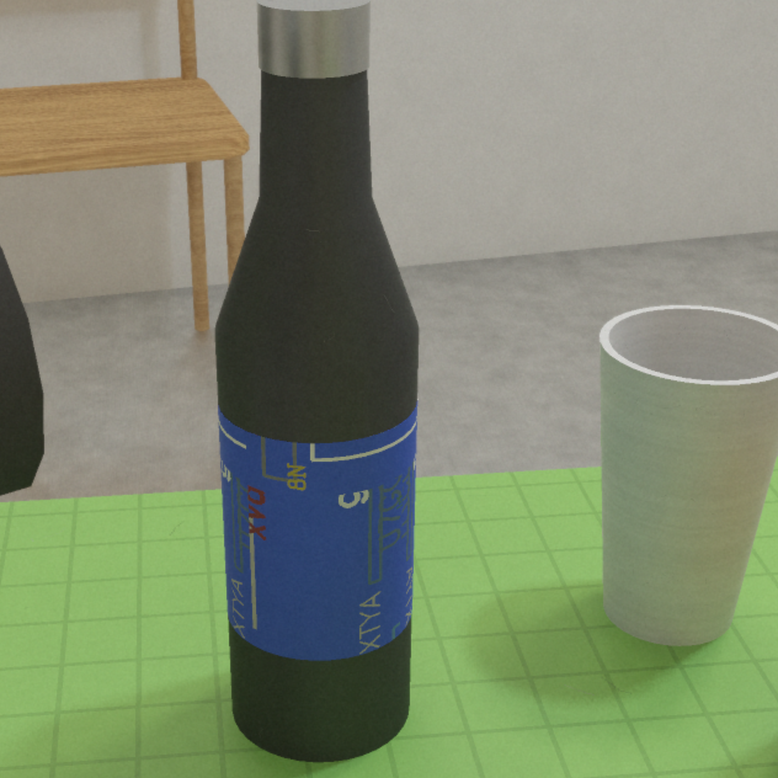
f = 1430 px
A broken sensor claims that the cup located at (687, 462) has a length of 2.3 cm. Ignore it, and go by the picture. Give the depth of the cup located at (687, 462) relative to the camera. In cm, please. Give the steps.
Real span ≈ 12.0 cm
Edge pixels: (624, 631), (712, 308)
Apparent span = √((712 − 624)² + (631 − 308)²) = 335 px
Depth = focal length × real span / apparent span = 1430 × 12.0 / 335 = 51.2 cm
